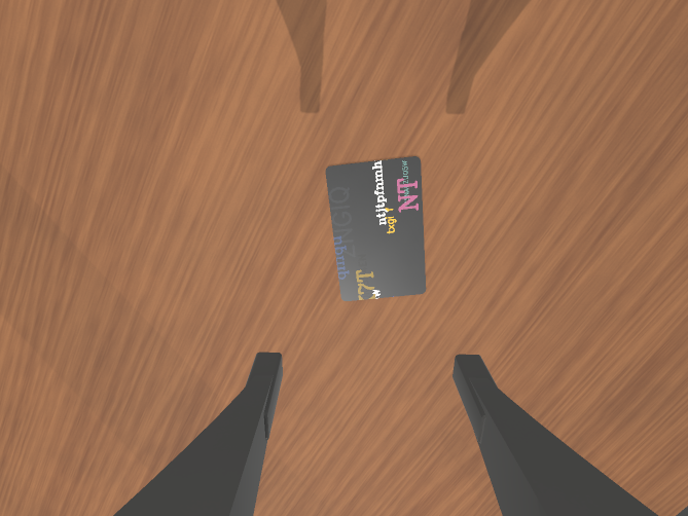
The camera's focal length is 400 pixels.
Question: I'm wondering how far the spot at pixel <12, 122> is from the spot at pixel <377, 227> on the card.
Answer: Around 21.2 cm.

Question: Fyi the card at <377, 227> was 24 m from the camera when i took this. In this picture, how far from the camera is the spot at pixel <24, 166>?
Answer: Around 22.4 cm.

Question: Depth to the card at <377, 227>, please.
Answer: About 23.7 cm, going by the photo. Is 24 m a typo?

